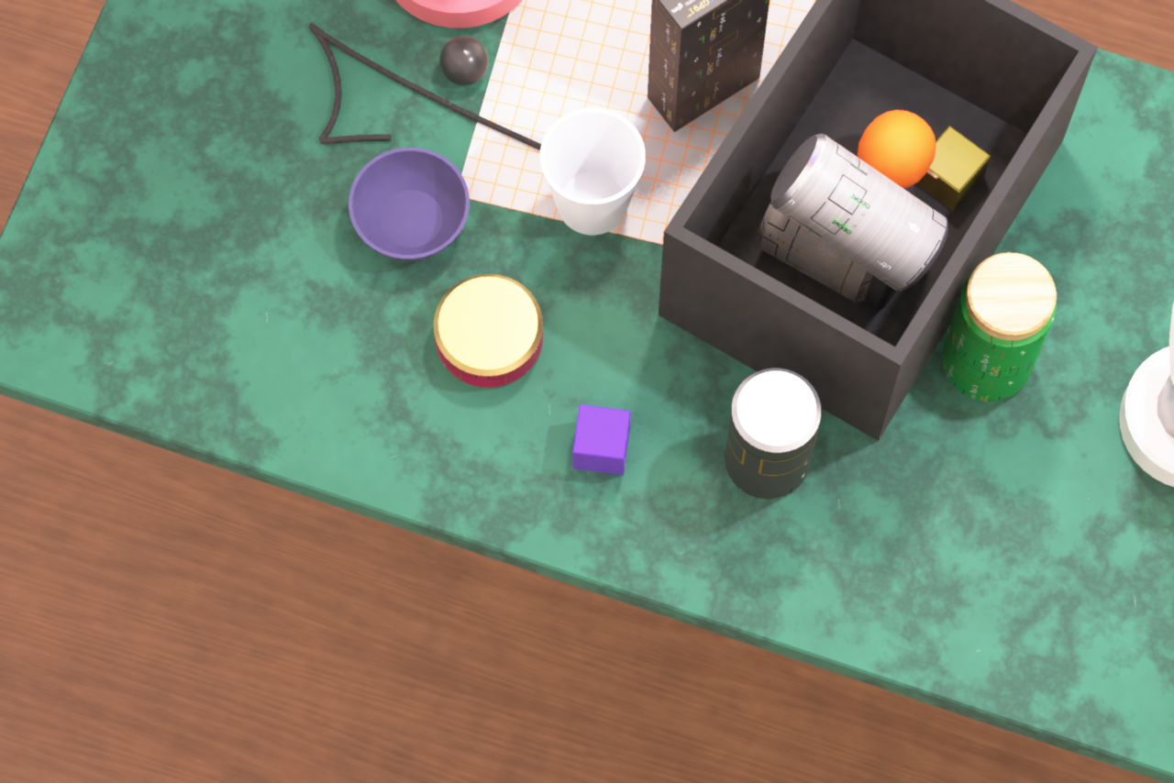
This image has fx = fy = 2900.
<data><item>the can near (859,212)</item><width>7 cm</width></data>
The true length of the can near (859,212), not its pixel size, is 14 cm.
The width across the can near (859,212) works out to 7 cm.
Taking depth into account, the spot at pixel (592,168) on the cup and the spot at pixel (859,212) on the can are 30 cm apart.
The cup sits 253 cm from the camera.
